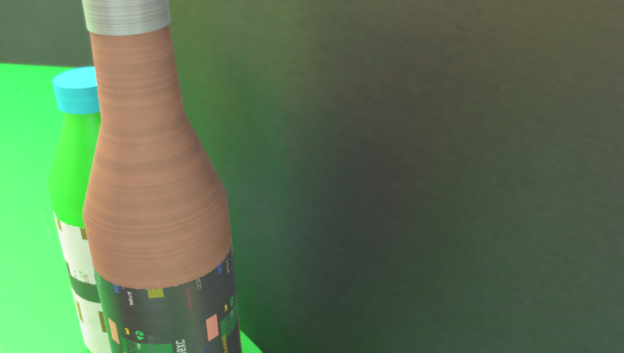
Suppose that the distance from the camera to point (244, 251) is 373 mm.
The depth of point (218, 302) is 286 mm.
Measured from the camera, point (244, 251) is 373 mm away.
